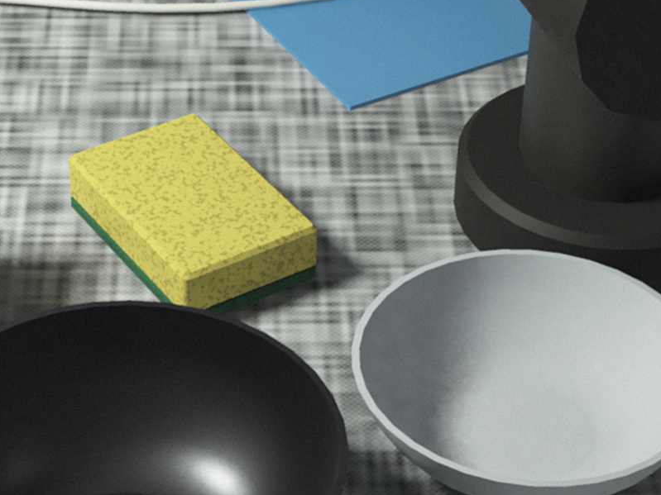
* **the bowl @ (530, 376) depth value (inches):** 35.5
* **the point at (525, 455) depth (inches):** 34
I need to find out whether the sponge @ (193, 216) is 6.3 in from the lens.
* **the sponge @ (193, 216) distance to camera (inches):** 37
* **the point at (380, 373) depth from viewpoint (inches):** 34.2
